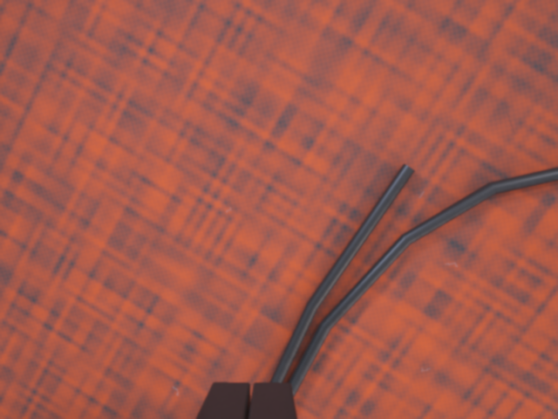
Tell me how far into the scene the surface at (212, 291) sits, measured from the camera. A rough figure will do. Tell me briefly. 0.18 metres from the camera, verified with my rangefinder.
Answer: Based on your figure, 0.18 metres.
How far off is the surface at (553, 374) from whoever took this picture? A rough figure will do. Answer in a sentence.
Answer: That's 0.17 metres.
